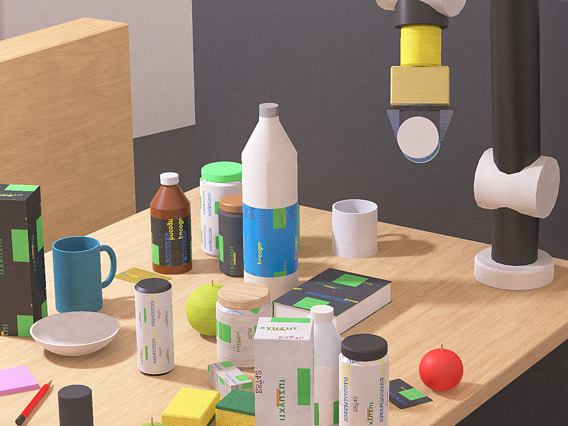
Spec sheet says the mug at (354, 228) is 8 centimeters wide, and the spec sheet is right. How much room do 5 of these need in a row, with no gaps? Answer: 40 centimeters
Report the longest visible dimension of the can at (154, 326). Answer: 15 centimeters
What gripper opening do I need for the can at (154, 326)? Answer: 5 centimeters
